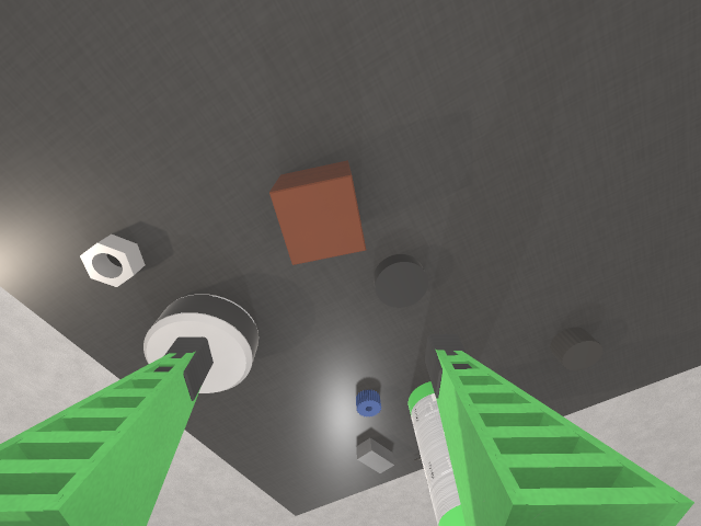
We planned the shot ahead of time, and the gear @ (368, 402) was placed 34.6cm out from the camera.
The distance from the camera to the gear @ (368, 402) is 34.6cm.
